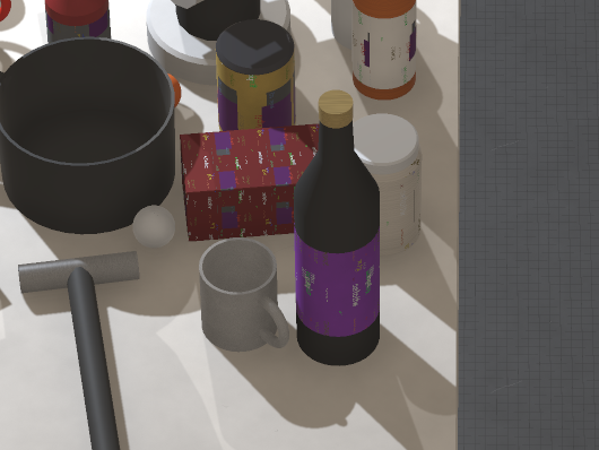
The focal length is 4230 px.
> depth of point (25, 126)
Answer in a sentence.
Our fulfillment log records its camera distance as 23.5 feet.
The camera is 23.5 feet from point (25, 126).
